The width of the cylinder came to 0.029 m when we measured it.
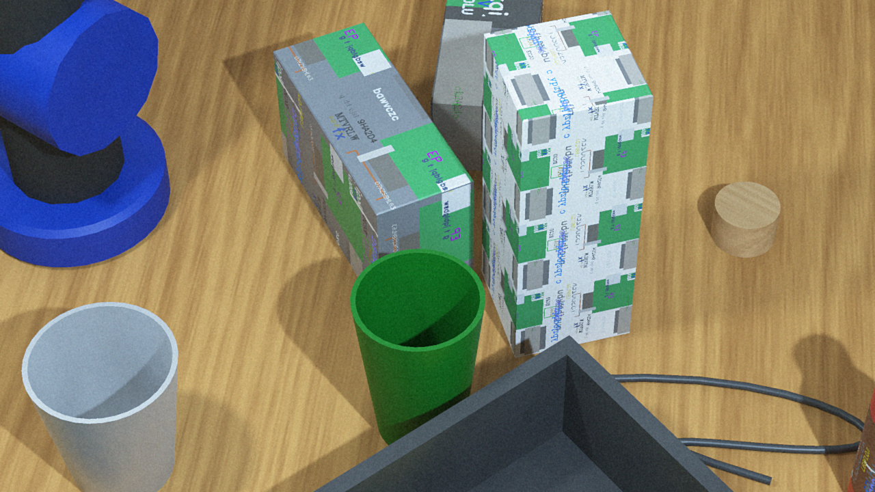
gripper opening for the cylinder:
0.029 m
